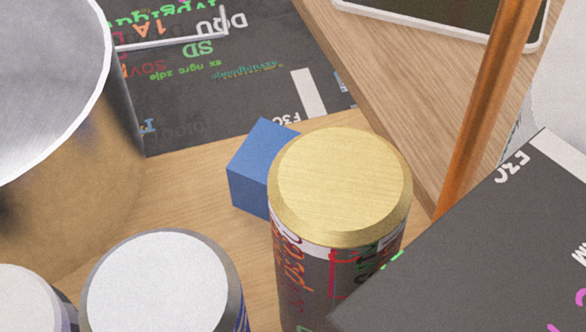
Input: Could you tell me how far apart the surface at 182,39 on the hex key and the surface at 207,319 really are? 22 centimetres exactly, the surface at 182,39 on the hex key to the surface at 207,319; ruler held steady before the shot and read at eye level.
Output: 22 centimetres.
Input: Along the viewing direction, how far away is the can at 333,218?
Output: 16.4 centimetres.
